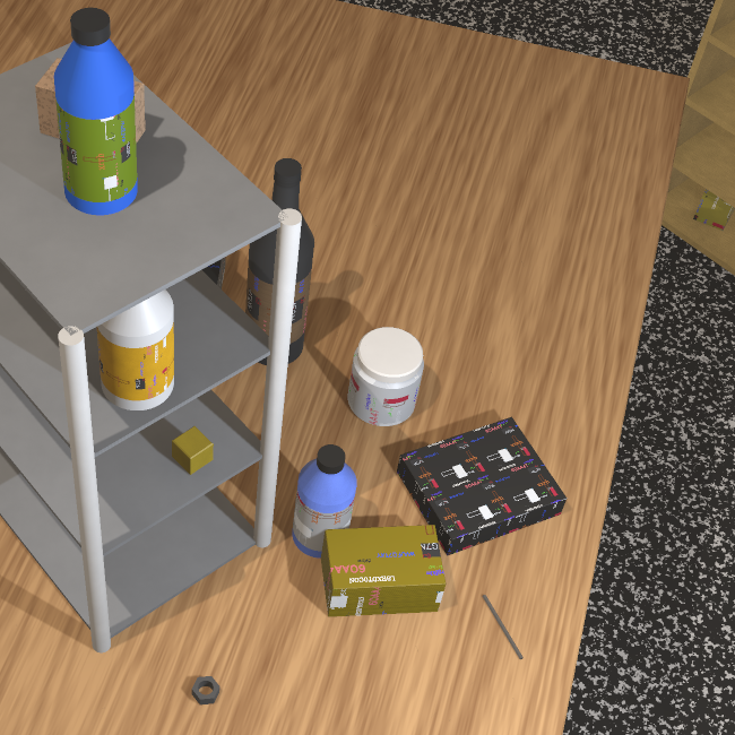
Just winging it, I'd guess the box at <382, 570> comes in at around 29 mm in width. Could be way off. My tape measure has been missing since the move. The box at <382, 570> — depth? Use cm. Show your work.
Physical size ≈ 12.9 cm
Opposite edges: (323, 573), (442, 567)
Apparent size = √((442 − 323)² + (573 − 567)²) = 119 px
Focal length ≈ 1380 px
Depth = focal length × physical size ÷ apparent size = 1380 × 12.9 ÷ 119 = 149.6 cm
